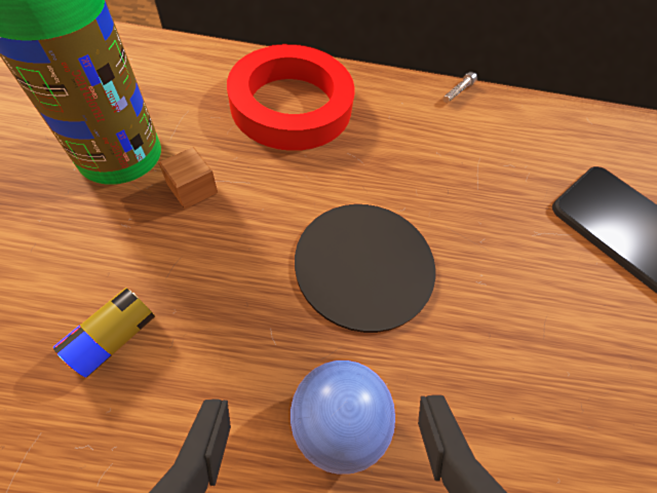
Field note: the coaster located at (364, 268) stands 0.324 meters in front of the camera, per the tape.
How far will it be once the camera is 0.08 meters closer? 0.244 meters.
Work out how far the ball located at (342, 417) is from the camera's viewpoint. 0.212 meters.
